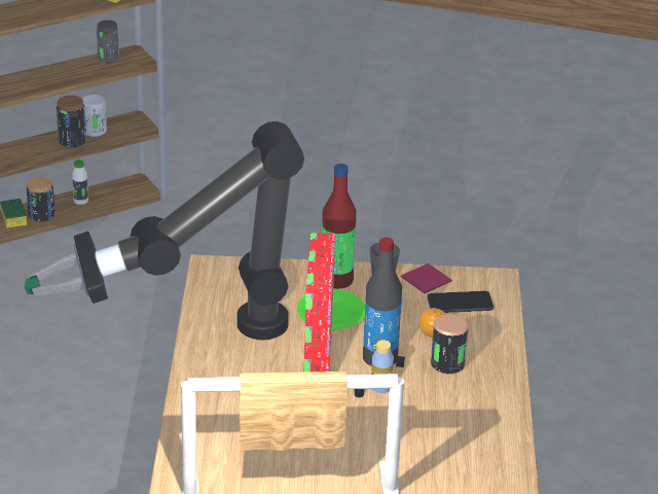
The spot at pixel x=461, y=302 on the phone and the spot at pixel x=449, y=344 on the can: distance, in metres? 0.27 m
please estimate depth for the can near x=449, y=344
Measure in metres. 3.86 m
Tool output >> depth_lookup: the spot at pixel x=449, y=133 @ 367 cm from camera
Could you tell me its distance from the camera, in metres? 3.67 m
